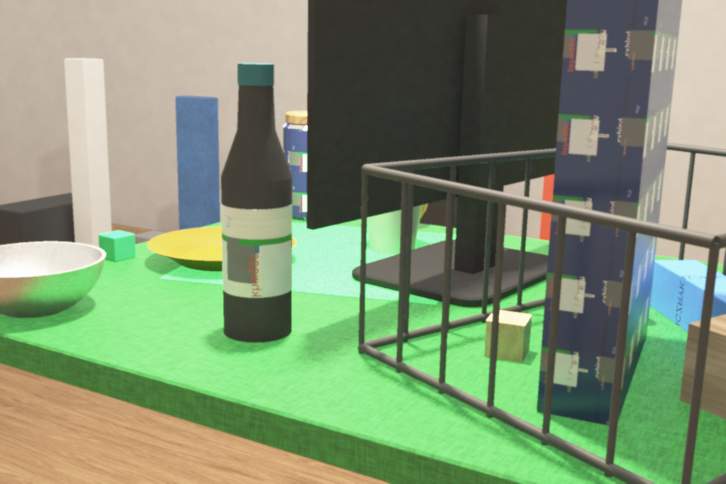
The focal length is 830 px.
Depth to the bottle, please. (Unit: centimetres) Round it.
68 centimetres.
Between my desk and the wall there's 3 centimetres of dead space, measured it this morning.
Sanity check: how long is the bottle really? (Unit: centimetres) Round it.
23 centimetres.
